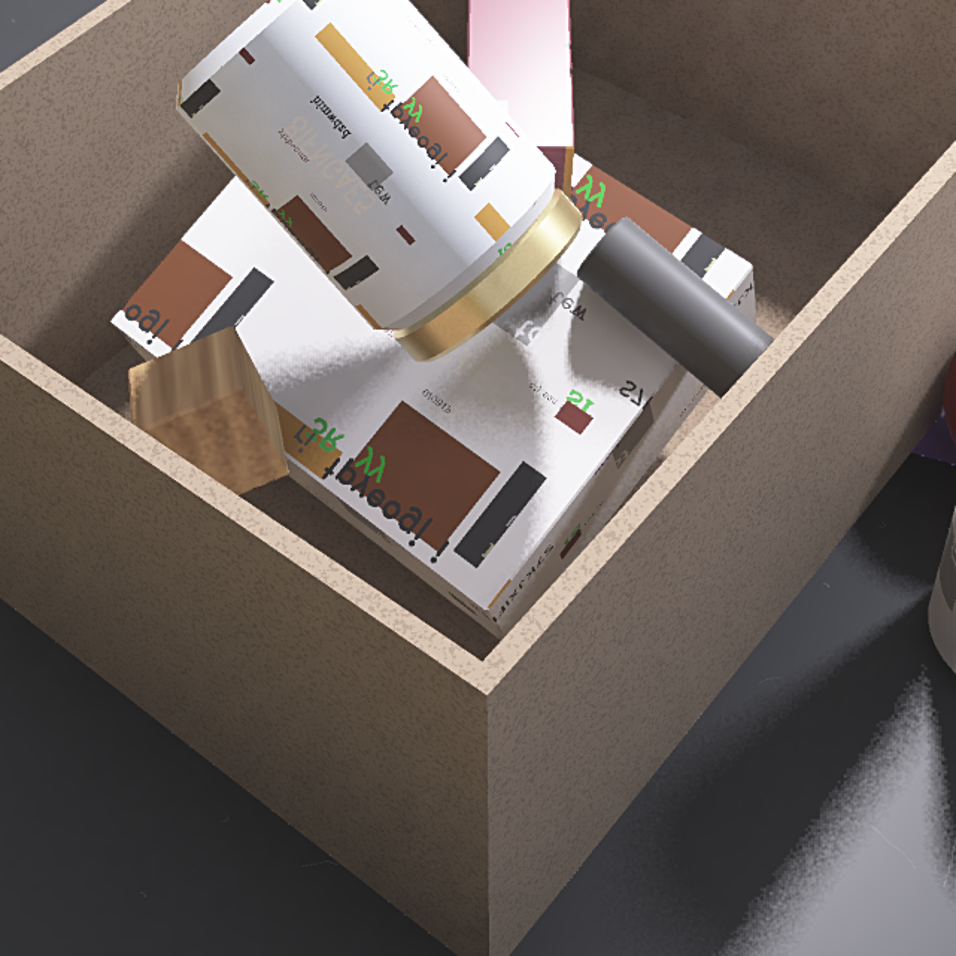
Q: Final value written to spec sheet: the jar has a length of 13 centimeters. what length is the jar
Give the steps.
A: Actual span ≈ 13.0 cm (as stated)
There's nothing to calculate: the length is 13.0 cm.
